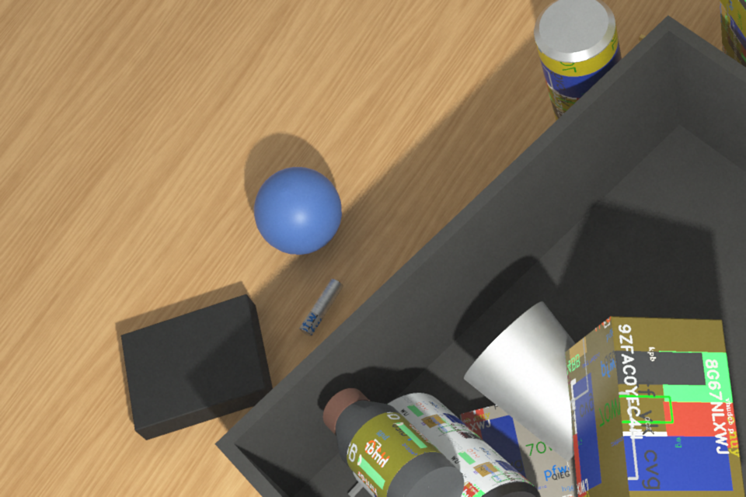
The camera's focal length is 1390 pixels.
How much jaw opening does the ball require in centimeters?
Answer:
6.2 centimeters
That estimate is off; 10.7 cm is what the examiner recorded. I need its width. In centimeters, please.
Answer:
10.7 centimeters
